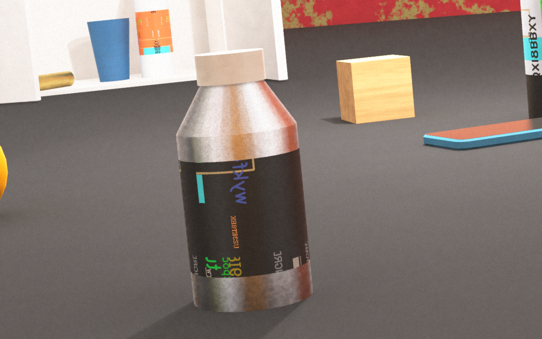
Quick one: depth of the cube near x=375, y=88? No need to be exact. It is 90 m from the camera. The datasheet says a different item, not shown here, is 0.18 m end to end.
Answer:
About 1.29 m, going by the photo. Is 90 m a typo?
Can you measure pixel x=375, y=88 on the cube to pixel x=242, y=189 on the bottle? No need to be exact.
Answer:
0.74 m
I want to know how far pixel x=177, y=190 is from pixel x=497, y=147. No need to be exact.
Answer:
0.25 m
